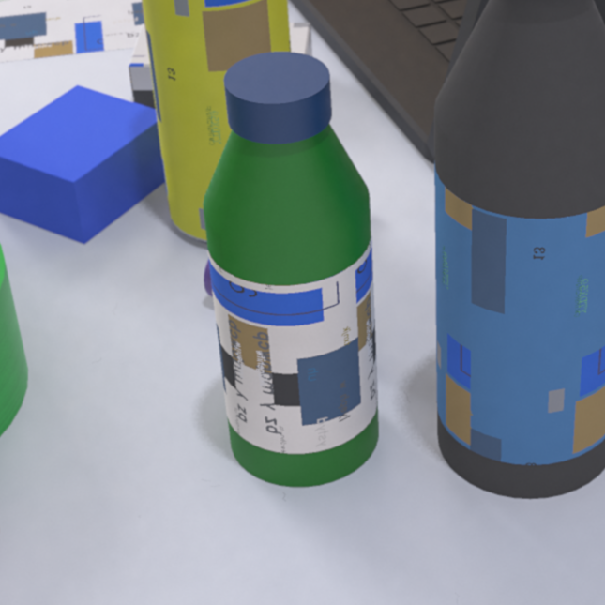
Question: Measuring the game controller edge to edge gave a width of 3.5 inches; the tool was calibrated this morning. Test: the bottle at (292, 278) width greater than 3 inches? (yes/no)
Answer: no

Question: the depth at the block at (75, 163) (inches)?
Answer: 23.5

